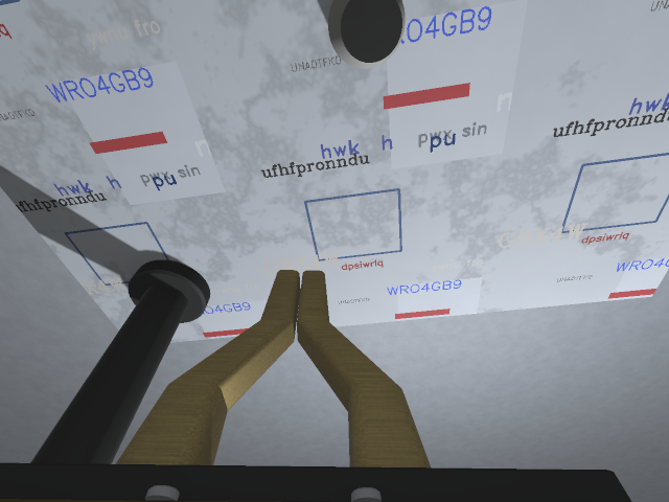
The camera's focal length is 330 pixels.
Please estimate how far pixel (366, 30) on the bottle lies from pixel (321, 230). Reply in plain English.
The Euclidean distance from pixel (366, 30) on the bottle to pixel (321, 230) measures 21.5 cm.
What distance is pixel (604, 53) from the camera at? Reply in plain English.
The z-distance from the camera to pixel (604, 53) is 25.5 cm.
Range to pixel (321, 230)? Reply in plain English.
Pixel (321, 230) is at a depth of 35.5 cm.
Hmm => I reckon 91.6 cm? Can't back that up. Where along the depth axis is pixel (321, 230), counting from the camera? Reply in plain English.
The distance from the camera to pixel (321, 230) is 35.5 cm.
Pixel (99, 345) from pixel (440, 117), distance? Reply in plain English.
The Euclidean distance from pixel (99, 345) to pixel (440, 117) measures 188.6 cm.
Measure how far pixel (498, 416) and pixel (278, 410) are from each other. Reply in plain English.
The straight-line distance between pixel (498, 416) and pixel (278, 410) is 133.4 cm.
